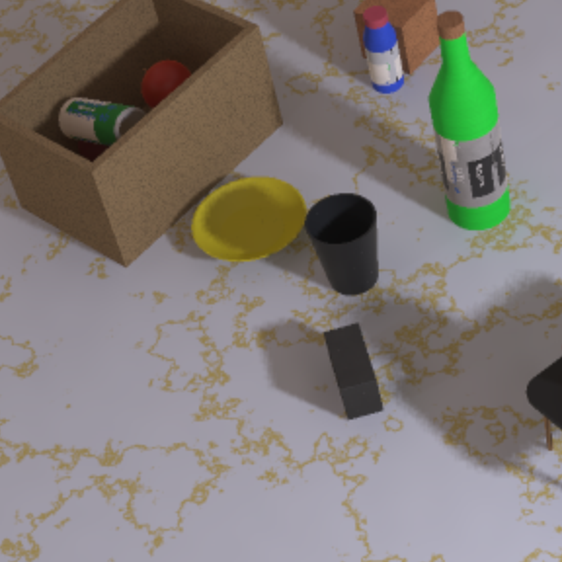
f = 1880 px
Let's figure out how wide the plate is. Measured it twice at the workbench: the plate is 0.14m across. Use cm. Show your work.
Physical size ≈ 14.0 cm (from the question)
Answer: 14.0 cm
